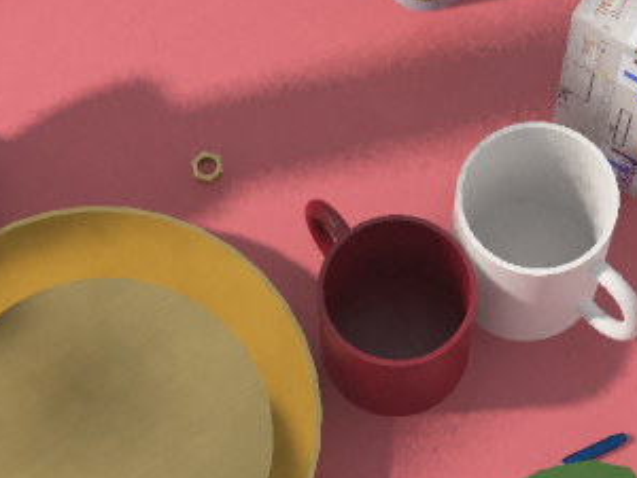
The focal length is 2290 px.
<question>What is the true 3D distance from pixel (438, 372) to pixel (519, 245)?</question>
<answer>Roughly 11.8 cm</answer>
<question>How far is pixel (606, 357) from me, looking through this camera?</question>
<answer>Roughly 124.7 cm</answer>
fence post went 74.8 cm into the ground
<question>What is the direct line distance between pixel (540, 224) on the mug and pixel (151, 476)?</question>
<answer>Roughly 25.6 cm</answer>
